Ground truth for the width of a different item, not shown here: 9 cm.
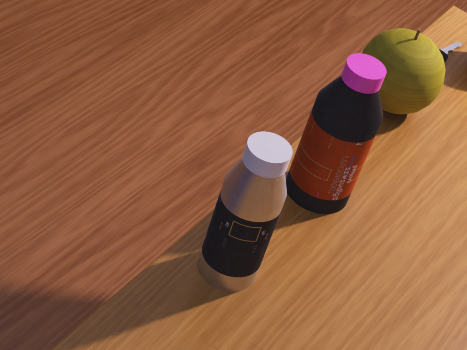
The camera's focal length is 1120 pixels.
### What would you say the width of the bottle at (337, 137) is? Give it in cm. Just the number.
5

